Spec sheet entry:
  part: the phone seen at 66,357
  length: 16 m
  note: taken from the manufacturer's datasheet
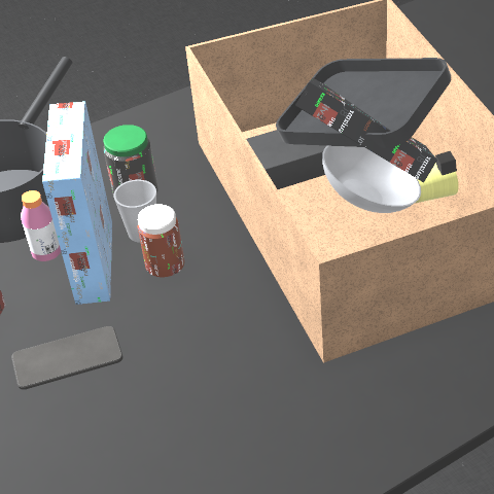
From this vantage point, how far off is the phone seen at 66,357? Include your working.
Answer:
16 m can't be right, so I'll go by the picture.
Physical size ≈ 15.9 cm
Edges: (15, 372), (118, 342)
Size in the image = √((118 − 15)² + (372 − 342)²) = 107 px
Focal length ≈ 1110 px
Distance = focal length × physical size ÷ size in the image = 1110 × 15.9 ÷ 107 = 164.9 cm
